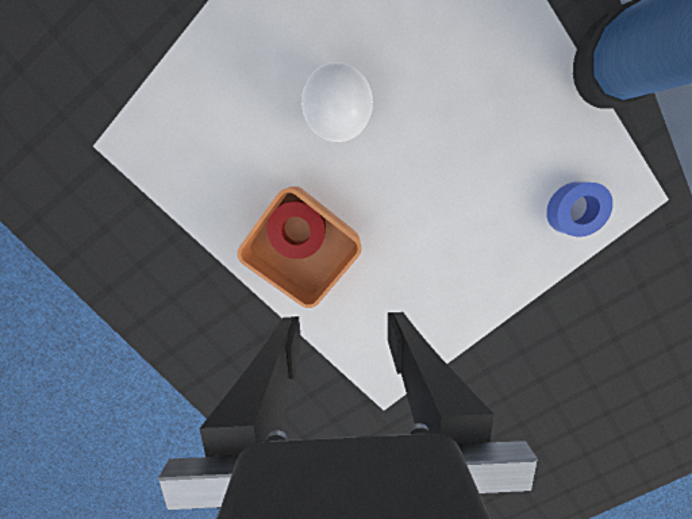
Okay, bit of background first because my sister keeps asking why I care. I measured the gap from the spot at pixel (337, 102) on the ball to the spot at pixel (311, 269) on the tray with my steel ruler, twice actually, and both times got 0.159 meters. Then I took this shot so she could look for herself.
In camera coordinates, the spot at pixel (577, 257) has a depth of 0.314 meters.
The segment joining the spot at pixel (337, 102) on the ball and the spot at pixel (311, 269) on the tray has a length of 0.159 meters.
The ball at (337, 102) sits 0.219 meters from the camera.
